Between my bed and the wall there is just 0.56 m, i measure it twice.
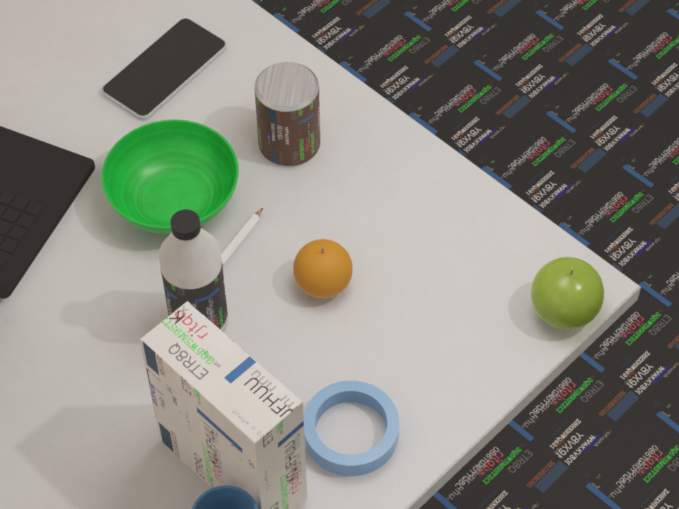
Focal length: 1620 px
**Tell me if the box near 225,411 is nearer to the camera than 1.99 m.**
yep

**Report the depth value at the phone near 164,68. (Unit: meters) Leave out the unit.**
2

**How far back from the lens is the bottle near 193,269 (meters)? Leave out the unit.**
1.67

